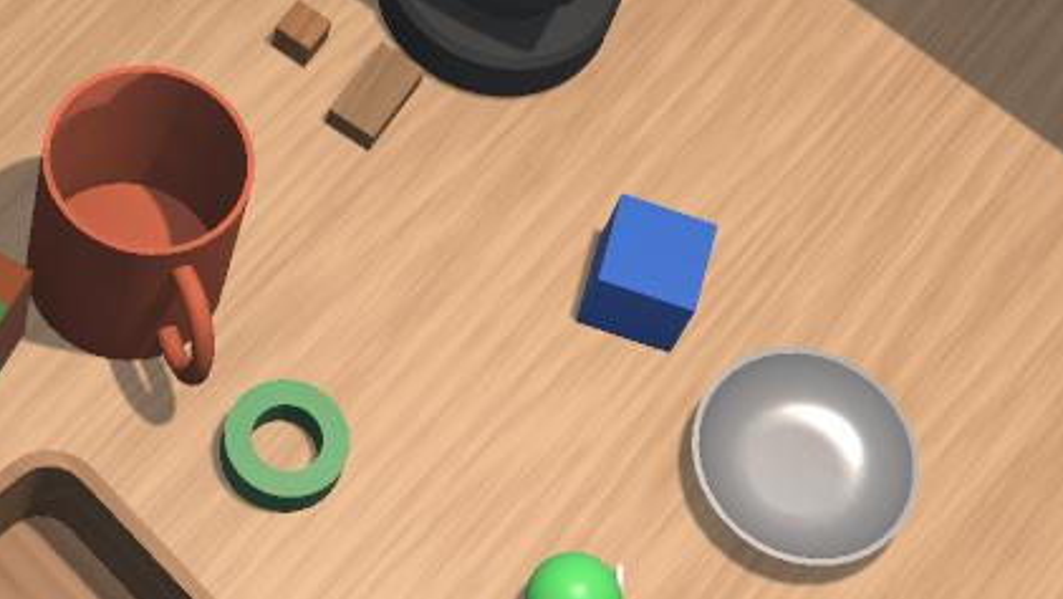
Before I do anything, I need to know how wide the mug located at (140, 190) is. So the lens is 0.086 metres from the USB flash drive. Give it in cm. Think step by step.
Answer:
Distance ≈ 130.0 cm
Edges: (36, 195), (236, 239)
Span in the image = √((236 − 36)² + (239 − 195)²) = 205 px
Focal length ≈ 3070 px
True span = distance × span in the image ÷ focal length = 130.0 × 205 ÷ 3070 = 8.7 cm
